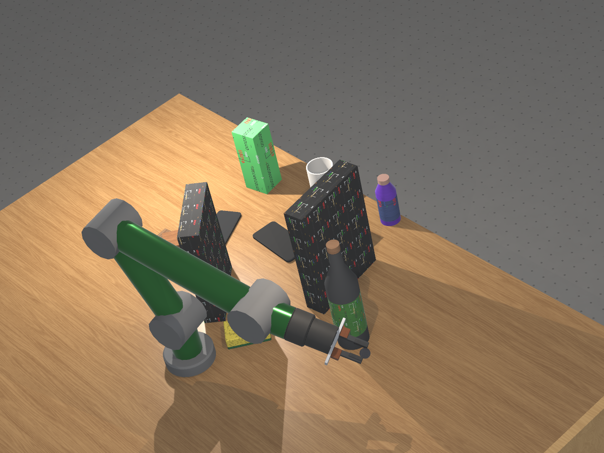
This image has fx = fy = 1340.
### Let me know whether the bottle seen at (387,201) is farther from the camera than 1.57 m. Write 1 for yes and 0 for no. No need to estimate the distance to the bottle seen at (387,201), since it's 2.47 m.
1

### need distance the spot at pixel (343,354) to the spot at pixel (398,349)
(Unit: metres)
0.26 m

